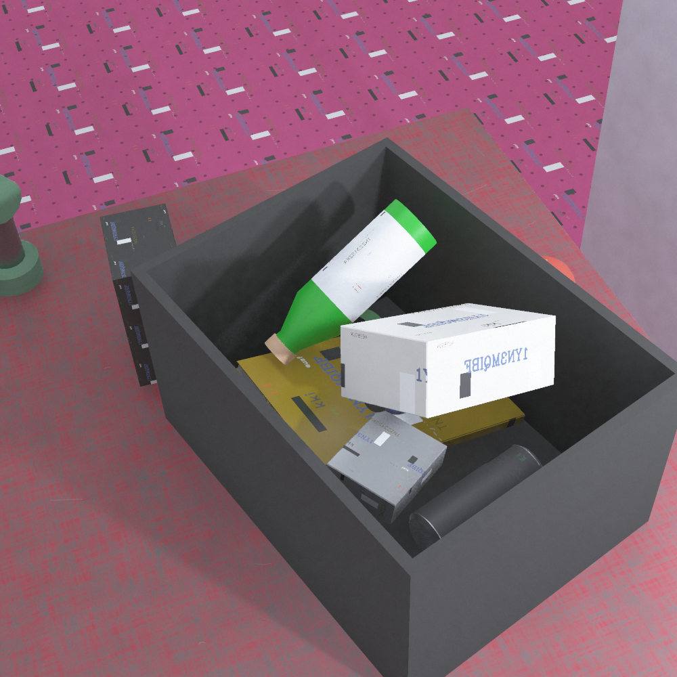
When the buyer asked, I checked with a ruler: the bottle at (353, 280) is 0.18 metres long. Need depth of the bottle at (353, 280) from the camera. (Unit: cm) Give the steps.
True size = 18.0 cm, as given
Edges: (275, 354), (417, 219)
Apparent size = √((417 − 275)² + (354 − 219)²) = 196 px
Focal length ≈ 1140 px
Distance = focal length × true size ÷ apparent size = 1140 × 18.0 ÷ 196 = 104.7 cm
